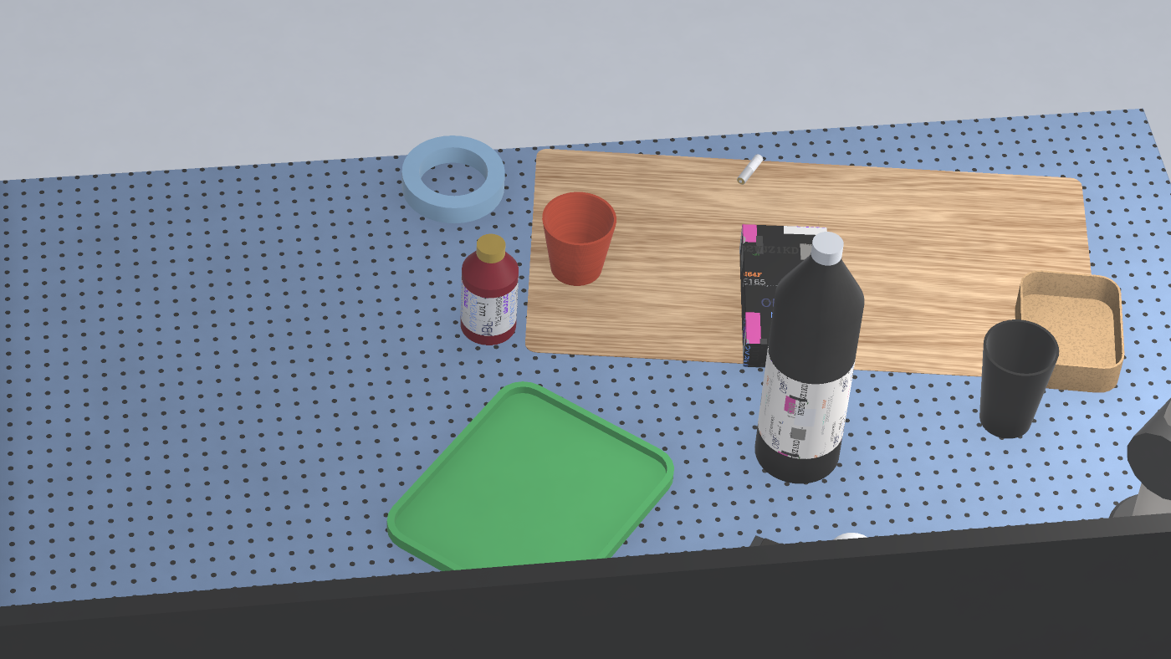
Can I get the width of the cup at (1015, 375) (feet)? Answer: Looks like 0.2 feet.
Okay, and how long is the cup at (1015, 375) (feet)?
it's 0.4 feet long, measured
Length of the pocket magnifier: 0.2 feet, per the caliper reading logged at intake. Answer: 0.4 feet.
